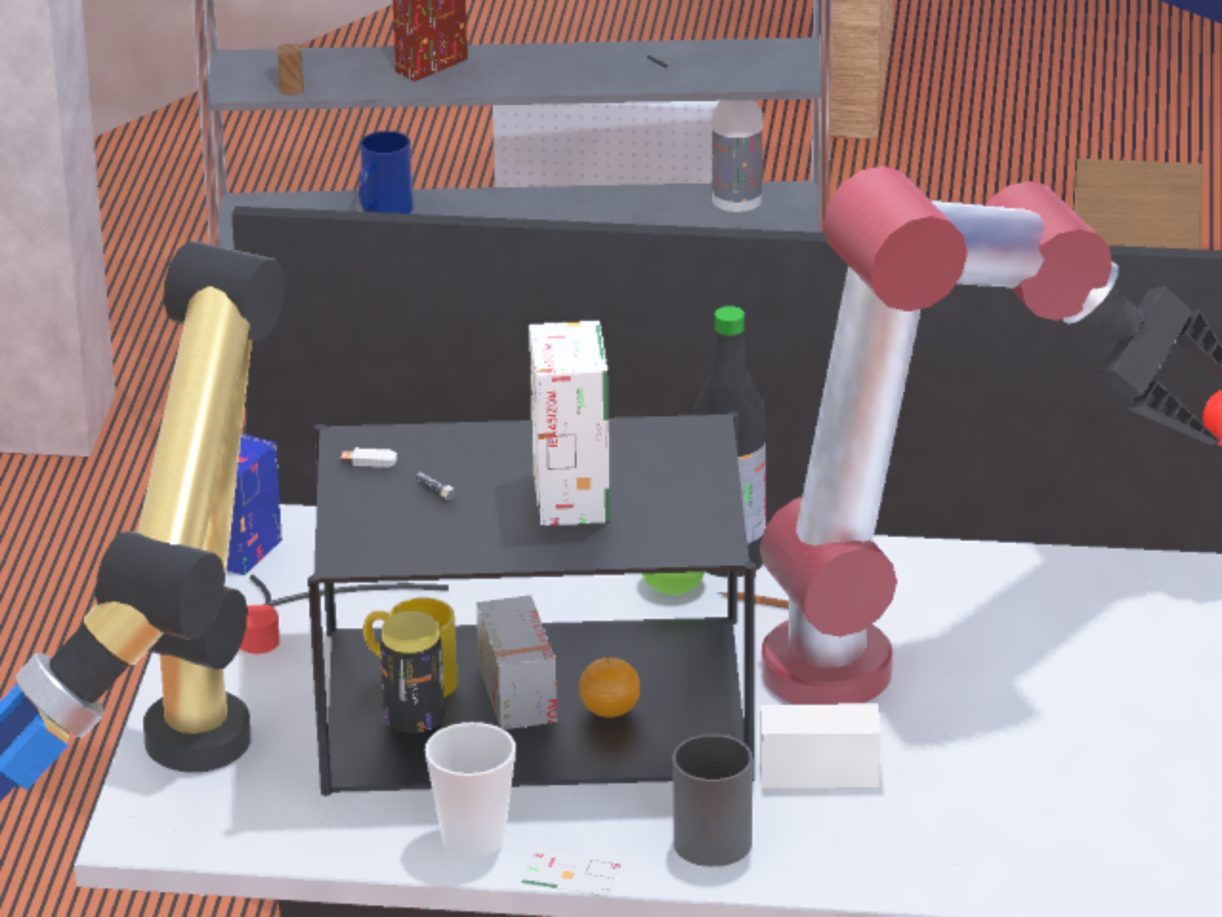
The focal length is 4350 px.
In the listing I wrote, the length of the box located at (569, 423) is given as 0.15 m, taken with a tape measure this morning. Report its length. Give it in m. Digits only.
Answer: 0.15
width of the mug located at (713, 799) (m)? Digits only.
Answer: 0.06
